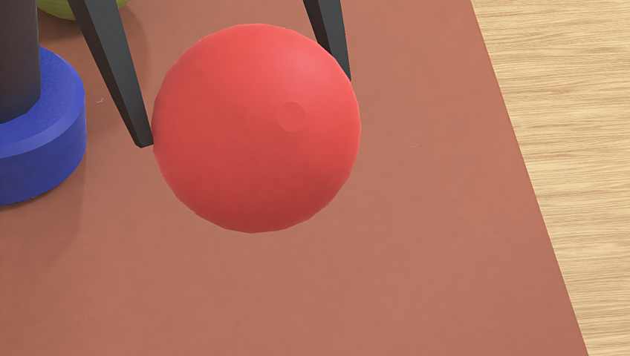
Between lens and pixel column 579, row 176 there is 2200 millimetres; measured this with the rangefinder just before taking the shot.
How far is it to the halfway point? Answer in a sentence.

It works out to 1100 millimetres.

